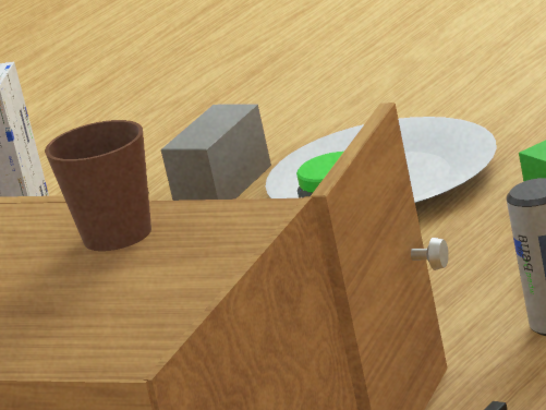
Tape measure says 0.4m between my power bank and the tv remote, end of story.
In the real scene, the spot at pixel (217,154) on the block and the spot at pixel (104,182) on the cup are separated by 0.73m, point to point.
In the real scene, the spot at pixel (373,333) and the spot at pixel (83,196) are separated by 0.28m, point to point.
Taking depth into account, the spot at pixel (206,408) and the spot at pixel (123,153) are 0.23m apart.
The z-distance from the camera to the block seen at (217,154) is 2.61m.
